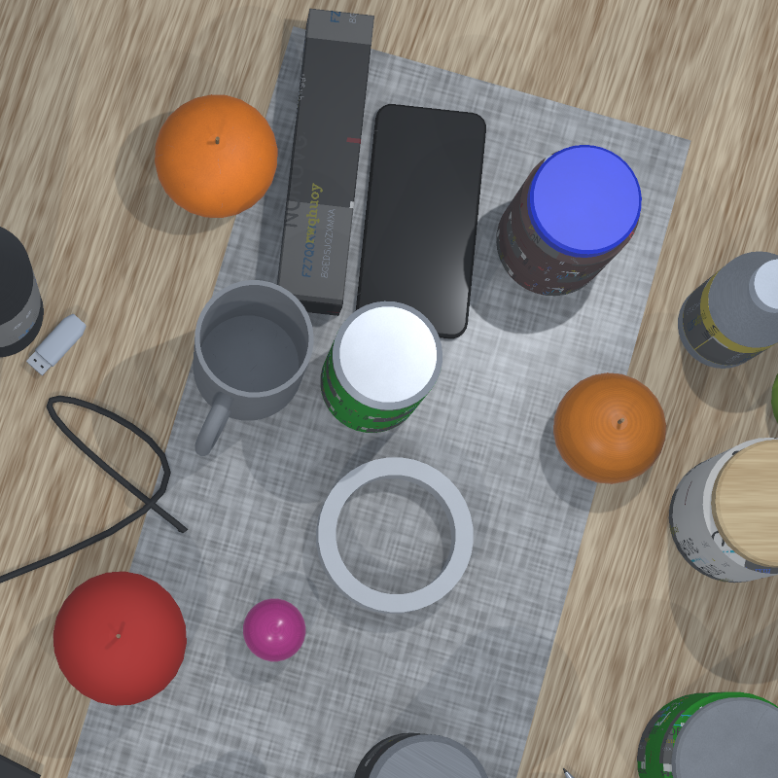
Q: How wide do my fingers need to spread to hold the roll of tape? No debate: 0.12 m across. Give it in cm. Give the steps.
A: Actual span ≈ 12.0 cm (as stated)
Answer: 12.0 cm
